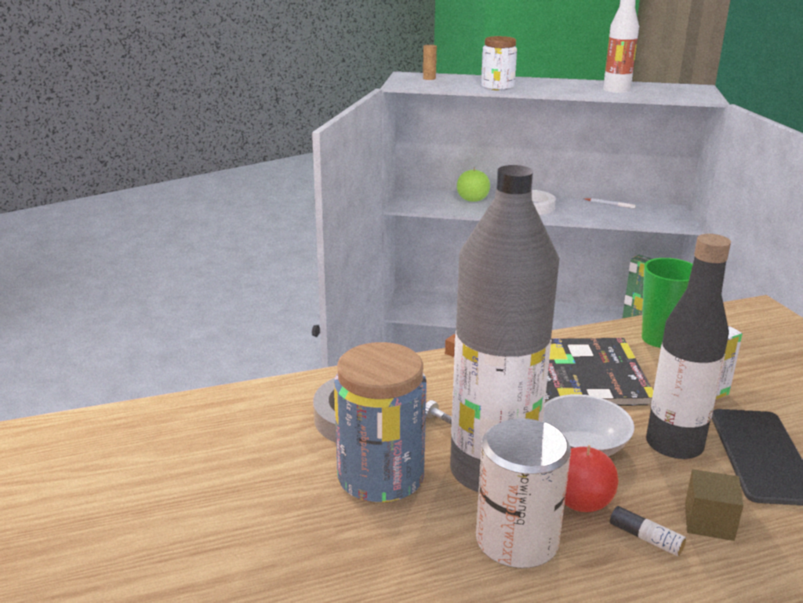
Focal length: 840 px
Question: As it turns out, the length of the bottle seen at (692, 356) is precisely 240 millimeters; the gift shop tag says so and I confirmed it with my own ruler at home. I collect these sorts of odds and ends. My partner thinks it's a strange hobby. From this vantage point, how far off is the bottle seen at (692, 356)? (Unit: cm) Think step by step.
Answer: Real span ≈ 24.0 cm, as given
Endpoints: (671, 457), (716, 234)
Apparent span = √((716 - 671)² + (457 - 234)²) = 227 px
Depth = focal length · real span / apparent span = 840 · 24.0 / 227 = 88.8 cm
